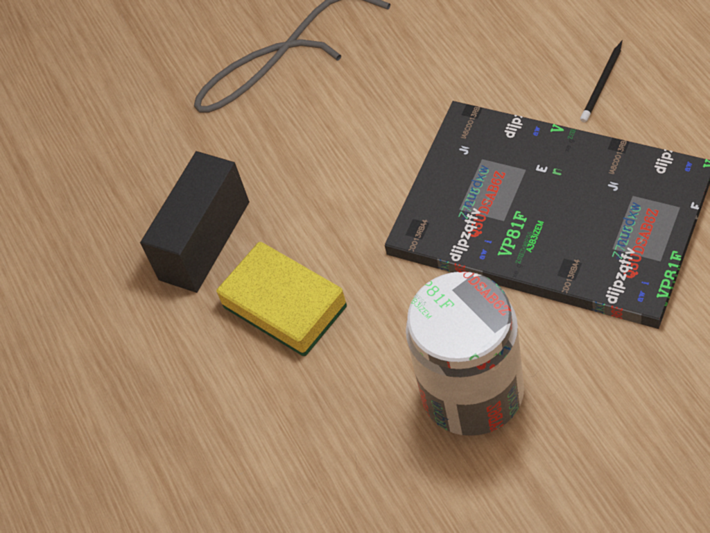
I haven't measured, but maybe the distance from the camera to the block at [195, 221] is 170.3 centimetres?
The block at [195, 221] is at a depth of 122.7 centimetres.
